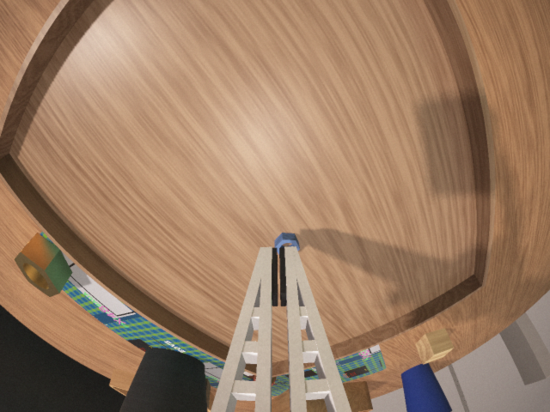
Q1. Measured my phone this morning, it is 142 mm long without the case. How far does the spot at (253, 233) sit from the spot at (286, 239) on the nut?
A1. Roughly 15 mm in a straight line.

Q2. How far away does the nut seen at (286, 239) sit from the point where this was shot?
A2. 102 mm, roughly.

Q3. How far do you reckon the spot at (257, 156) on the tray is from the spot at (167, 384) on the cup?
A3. Looks like 194 mm.

